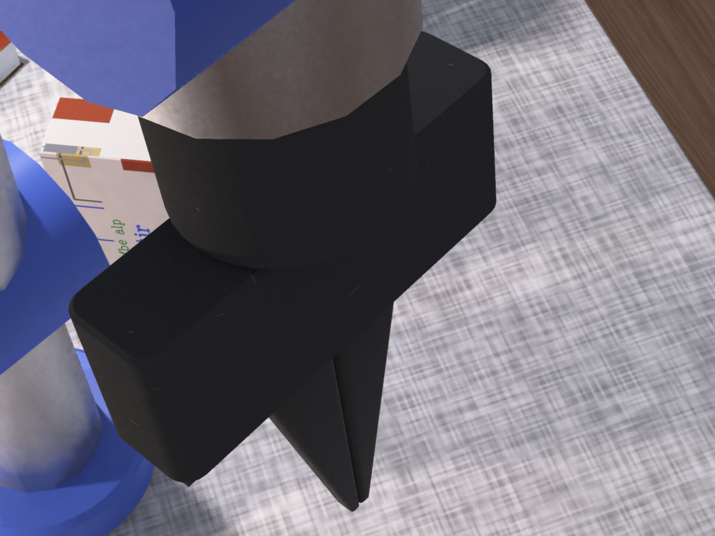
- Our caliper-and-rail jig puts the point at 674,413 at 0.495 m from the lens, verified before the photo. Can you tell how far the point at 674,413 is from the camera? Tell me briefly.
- The scene depth at the point at 674,413 is 0.495 m.
